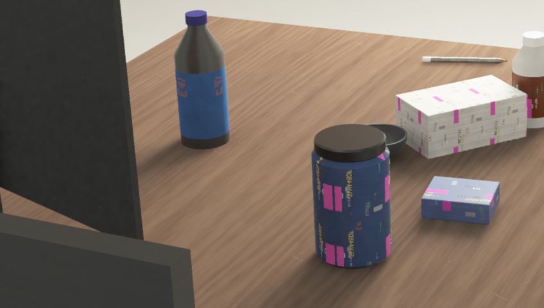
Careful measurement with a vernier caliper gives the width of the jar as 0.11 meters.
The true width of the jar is 0.11 meters.
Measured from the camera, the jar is 1.92 meters away.
